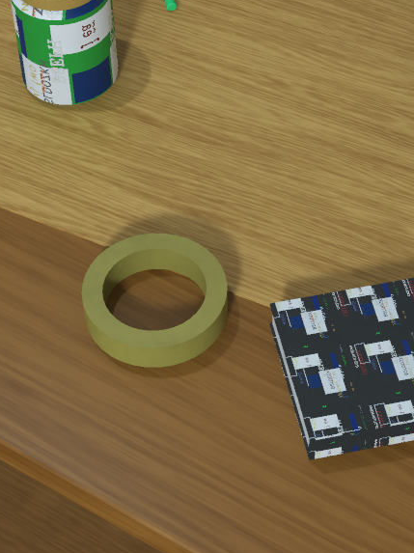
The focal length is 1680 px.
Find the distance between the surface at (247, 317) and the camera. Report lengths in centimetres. 123.4 centimeters.
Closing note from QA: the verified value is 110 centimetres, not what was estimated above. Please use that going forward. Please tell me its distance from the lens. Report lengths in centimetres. 110 centimeters.
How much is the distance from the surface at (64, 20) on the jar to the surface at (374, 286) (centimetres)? 28.4 centimeters.
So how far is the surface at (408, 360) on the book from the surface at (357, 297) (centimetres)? 5.8 centimeters.
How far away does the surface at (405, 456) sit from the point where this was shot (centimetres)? 103.1 centimeters.
